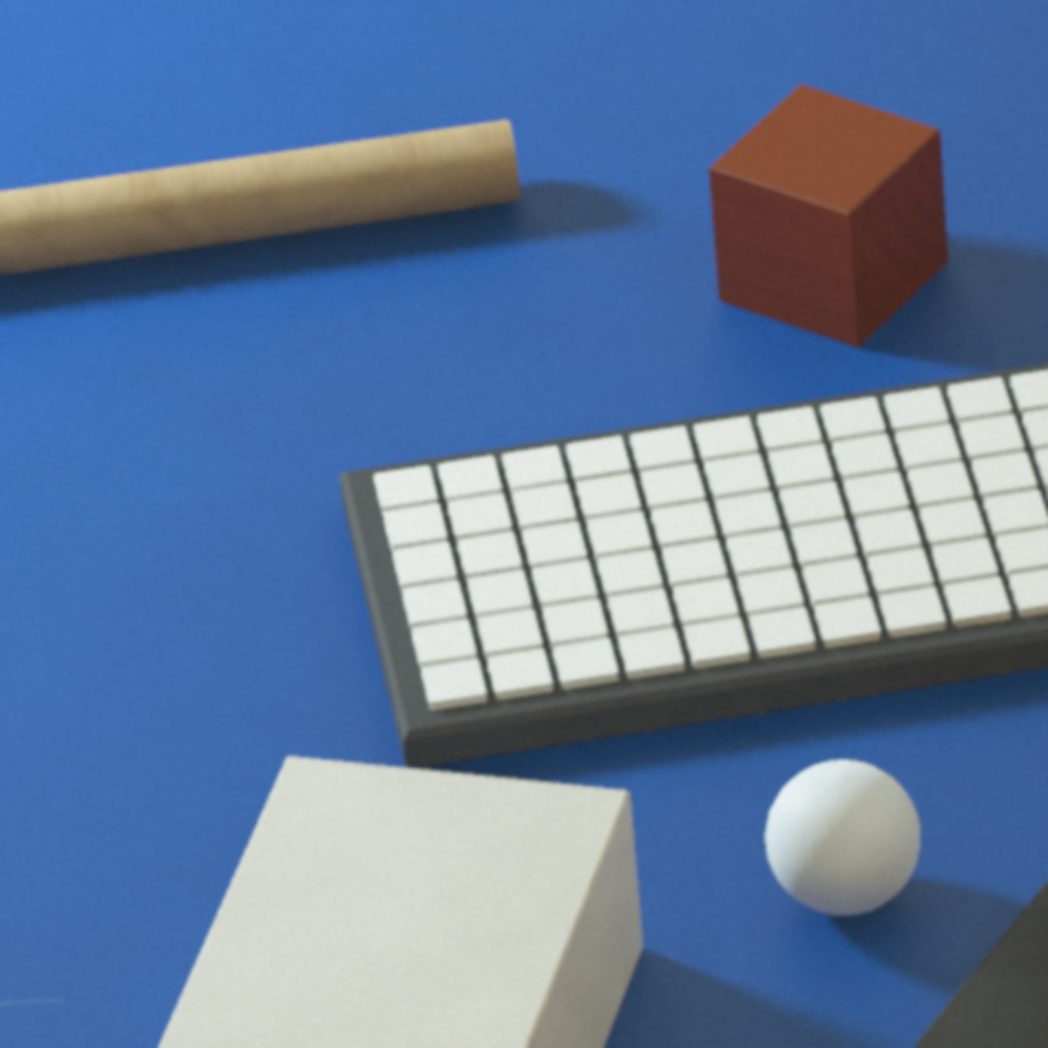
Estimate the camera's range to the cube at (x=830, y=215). Around 3.06 meters
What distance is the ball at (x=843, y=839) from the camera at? Around 2.84 meters
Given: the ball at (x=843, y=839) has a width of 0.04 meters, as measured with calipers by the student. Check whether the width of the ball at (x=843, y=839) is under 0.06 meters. Yep
